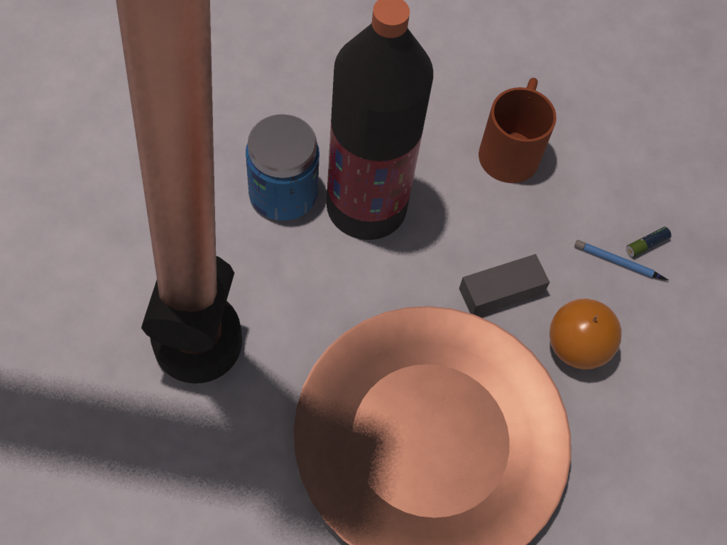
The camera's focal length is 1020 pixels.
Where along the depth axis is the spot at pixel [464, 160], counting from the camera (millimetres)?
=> 1137 mm
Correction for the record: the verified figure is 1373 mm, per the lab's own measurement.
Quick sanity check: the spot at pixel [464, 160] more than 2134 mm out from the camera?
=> no
